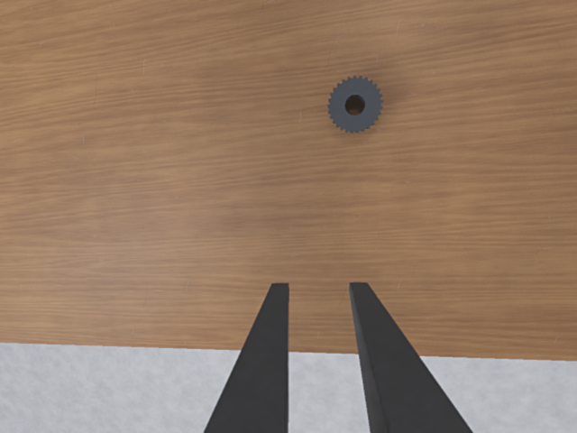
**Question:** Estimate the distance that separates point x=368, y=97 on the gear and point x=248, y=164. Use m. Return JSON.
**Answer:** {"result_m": 0.087}

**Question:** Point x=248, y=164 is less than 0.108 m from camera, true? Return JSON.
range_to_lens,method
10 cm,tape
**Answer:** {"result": true}

